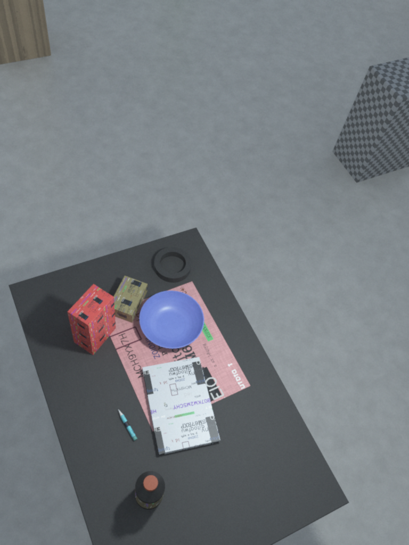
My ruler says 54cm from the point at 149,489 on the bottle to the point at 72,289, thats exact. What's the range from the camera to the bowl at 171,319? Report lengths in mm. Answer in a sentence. The camera is 1278 mm from the bowl at 171,319.
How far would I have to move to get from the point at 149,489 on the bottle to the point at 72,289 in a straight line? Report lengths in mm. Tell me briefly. Using the given value, 540 mm.
